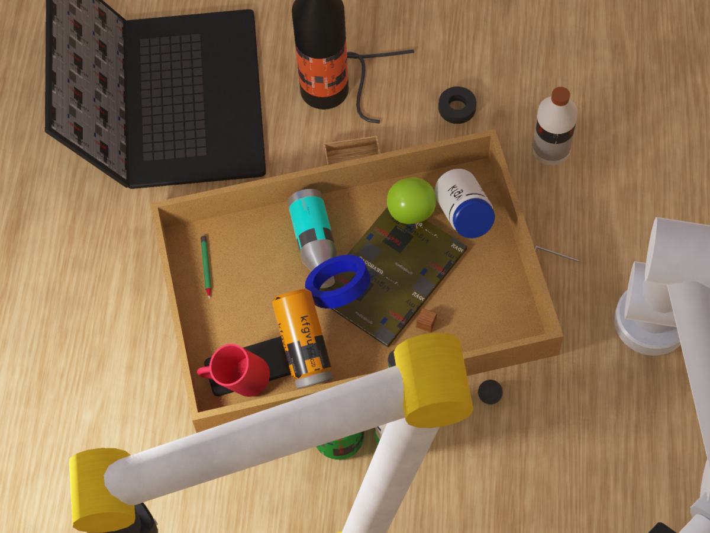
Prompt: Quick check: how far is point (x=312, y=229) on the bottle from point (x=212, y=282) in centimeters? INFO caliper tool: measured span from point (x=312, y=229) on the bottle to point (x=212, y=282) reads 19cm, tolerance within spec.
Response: 19cm

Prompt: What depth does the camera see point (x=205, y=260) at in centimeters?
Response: 239cm

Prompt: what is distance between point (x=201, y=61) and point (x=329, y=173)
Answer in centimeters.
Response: 36cm

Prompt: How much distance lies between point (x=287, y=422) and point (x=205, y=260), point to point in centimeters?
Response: 89cm

